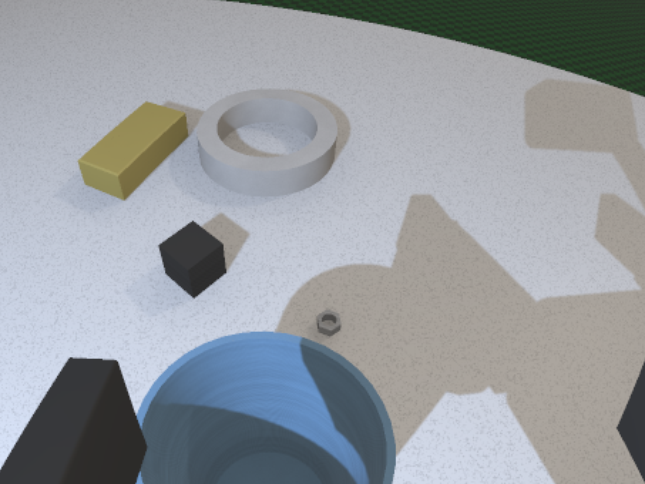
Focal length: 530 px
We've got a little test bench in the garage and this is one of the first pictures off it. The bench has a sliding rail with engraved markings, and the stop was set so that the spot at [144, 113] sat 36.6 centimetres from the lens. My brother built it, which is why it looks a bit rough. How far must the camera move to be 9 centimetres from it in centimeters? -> 27.6 centimetres.
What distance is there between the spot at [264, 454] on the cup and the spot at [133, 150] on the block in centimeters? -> Around 21.8 centimetres.
